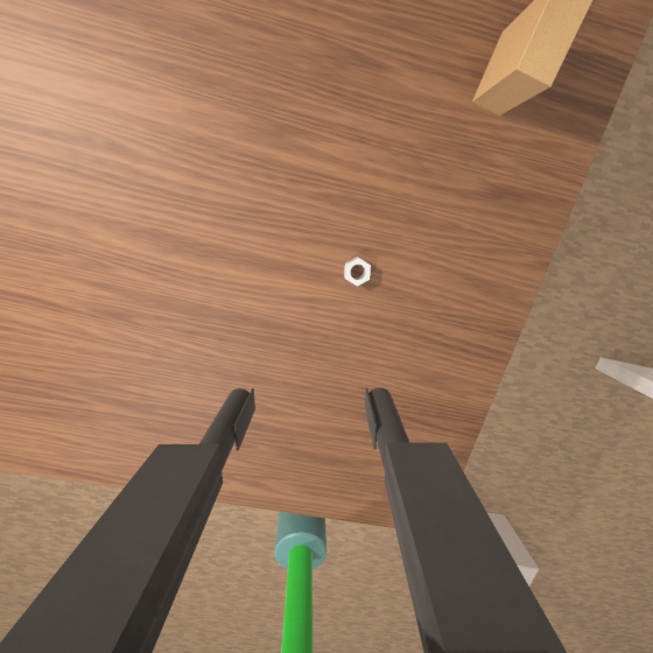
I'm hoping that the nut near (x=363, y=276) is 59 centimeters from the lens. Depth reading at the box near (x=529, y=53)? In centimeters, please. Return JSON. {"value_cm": 31.4}
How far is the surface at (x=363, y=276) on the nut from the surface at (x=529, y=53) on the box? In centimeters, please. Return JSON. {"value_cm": 27}
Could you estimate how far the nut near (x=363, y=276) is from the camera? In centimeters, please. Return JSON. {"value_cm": 44.9}
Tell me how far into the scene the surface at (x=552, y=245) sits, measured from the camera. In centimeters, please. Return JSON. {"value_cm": 46.2}
